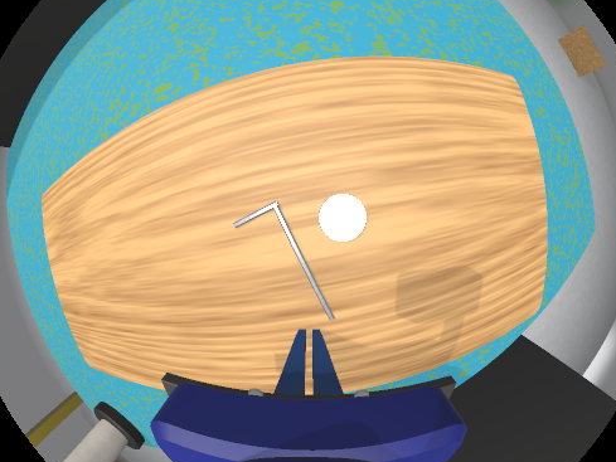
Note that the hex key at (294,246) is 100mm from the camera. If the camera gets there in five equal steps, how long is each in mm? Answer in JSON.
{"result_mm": 20}
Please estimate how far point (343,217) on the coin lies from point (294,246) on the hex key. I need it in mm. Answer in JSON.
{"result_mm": 26}
